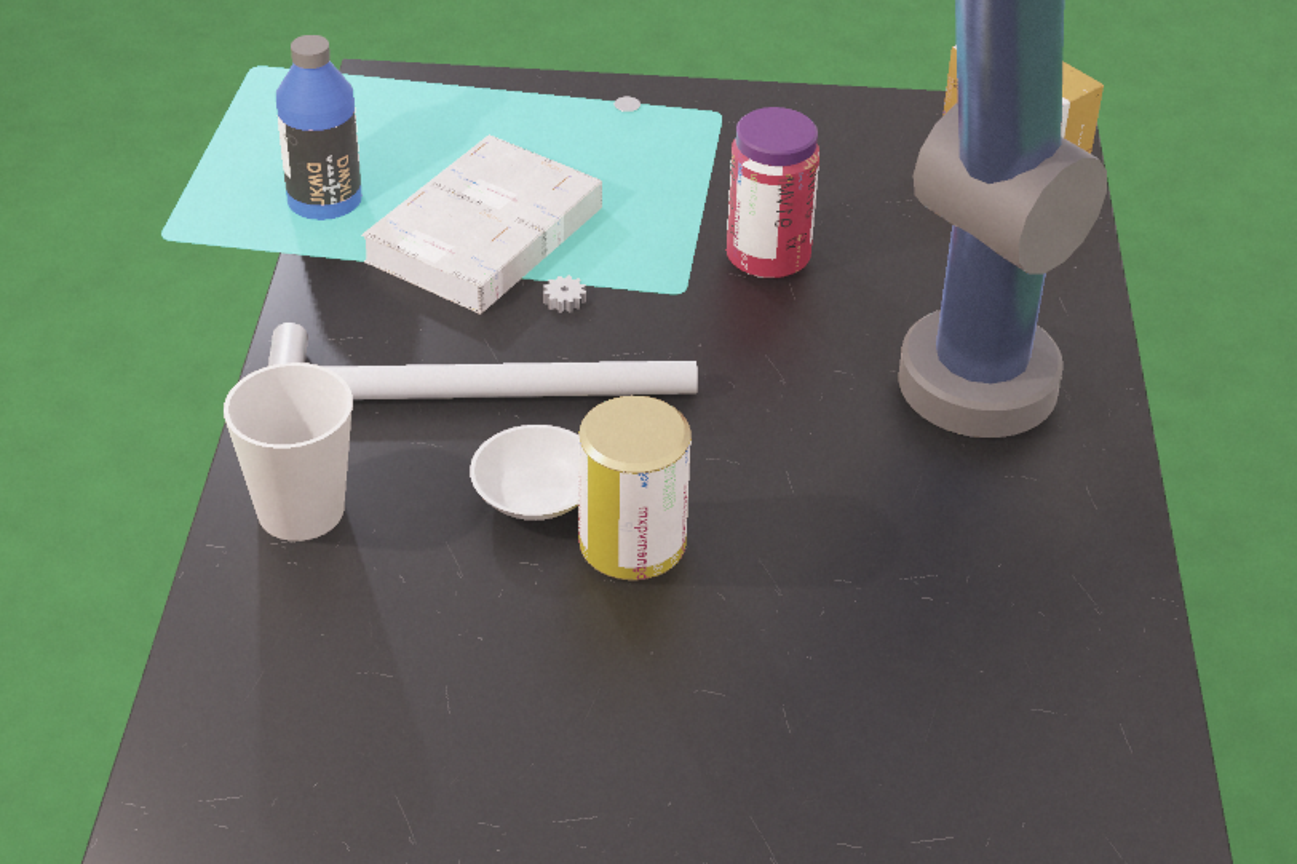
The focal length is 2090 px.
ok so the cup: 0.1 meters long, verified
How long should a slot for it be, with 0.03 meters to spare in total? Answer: That would be 0.13 meters.
